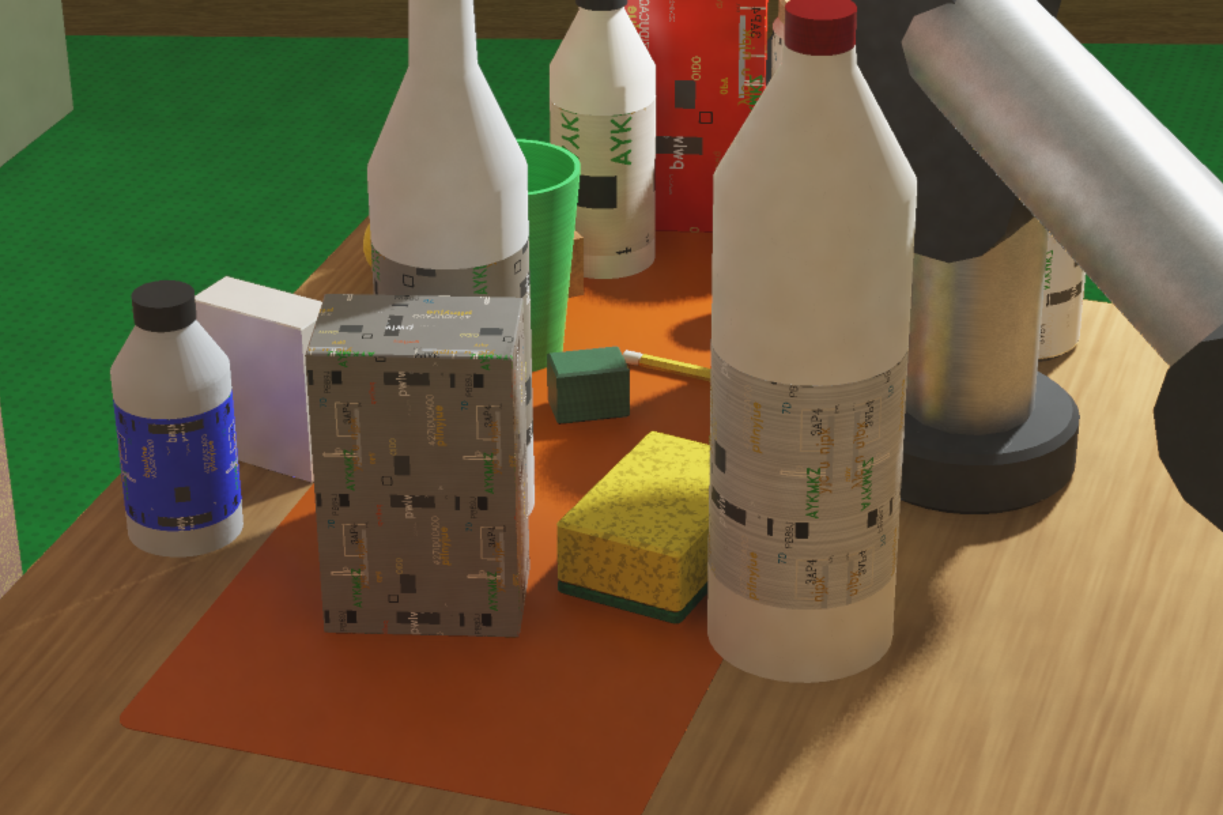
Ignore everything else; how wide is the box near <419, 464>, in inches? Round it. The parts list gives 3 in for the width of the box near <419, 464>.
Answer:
3 in
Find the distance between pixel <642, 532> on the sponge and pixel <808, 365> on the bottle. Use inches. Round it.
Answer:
I get 5 in.
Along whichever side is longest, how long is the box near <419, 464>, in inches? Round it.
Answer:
It's 5 in long.
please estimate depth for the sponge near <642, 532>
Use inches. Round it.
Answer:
Depth: 41 in.
